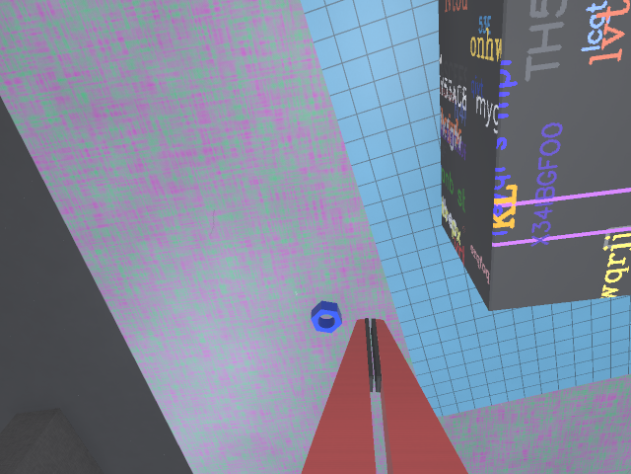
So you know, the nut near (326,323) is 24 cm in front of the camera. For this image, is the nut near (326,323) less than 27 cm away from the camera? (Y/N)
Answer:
Y
